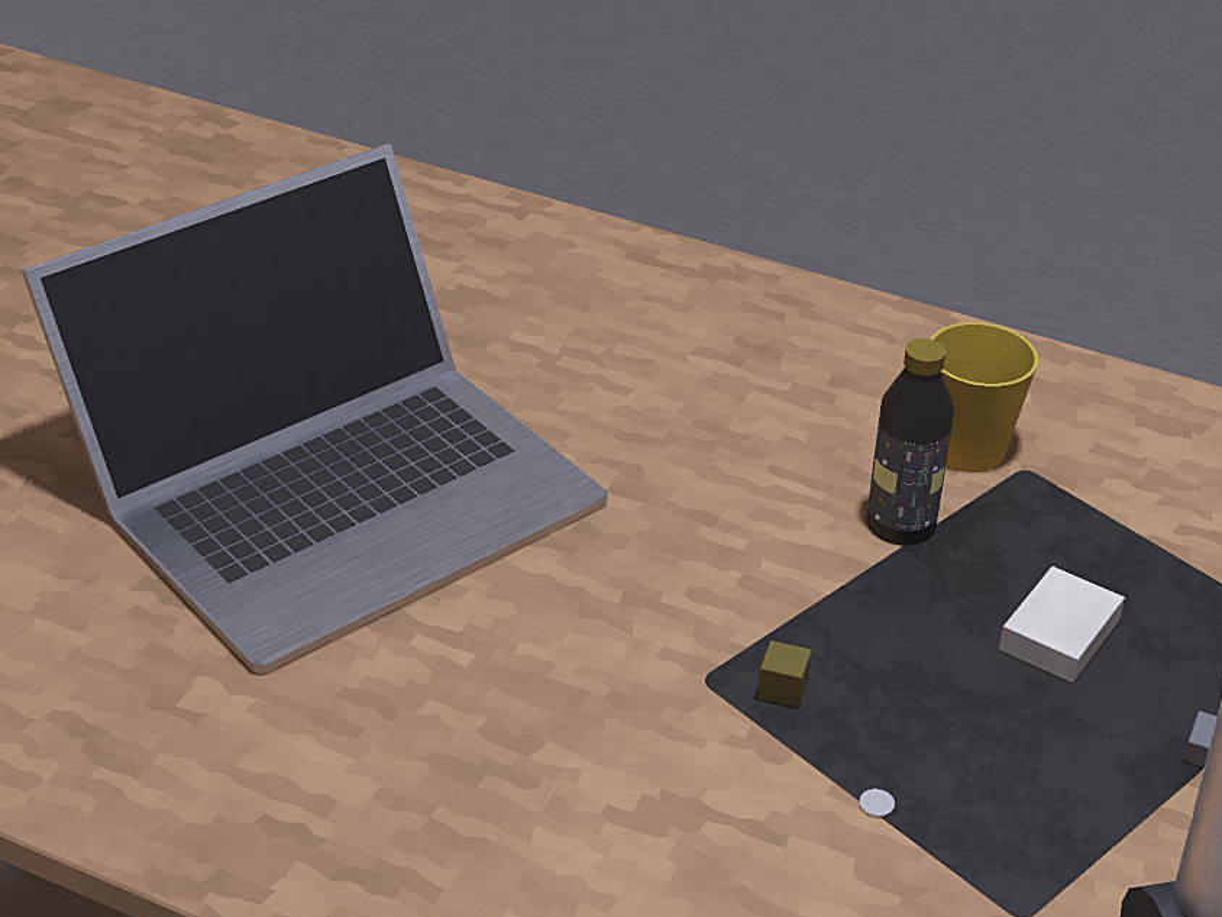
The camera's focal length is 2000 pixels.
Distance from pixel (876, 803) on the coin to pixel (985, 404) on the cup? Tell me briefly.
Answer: Around 0.38 m, point to point.
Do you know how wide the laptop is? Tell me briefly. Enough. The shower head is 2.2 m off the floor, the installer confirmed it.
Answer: About 0.32 m.
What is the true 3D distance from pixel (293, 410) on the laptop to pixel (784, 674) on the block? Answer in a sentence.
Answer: That's roughly 0.48 m.
